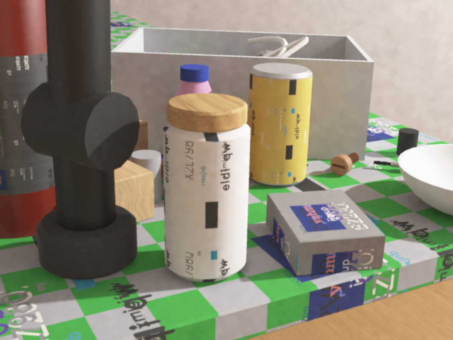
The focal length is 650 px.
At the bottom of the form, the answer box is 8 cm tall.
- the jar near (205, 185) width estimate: 6 cm
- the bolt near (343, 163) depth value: 72 cm
